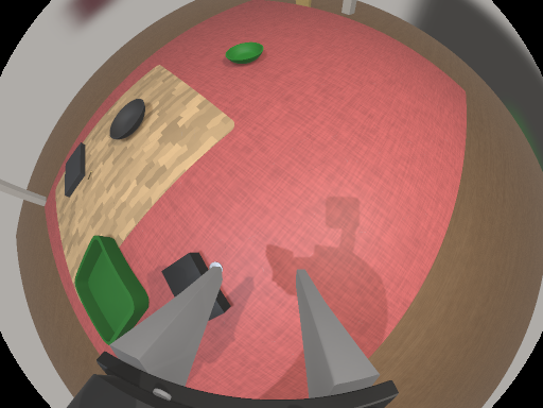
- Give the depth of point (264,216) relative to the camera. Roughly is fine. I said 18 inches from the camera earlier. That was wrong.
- 9 inches
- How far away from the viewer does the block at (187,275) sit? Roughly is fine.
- 8 inches
